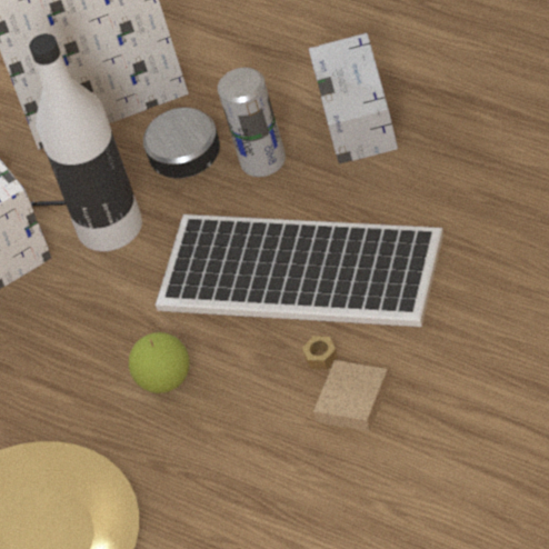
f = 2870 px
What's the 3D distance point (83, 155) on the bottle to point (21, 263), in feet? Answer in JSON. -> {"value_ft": 0.6}
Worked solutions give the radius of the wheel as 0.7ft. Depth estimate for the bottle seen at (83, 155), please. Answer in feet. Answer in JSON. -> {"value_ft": 10.3}
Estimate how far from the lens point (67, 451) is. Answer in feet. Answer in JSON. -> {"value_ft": 10.1}
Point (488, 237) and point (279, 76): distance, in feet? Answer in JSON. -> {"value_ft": 1.2}
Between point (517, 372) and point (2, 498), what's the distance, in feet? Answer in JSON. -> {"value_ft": 1.8}
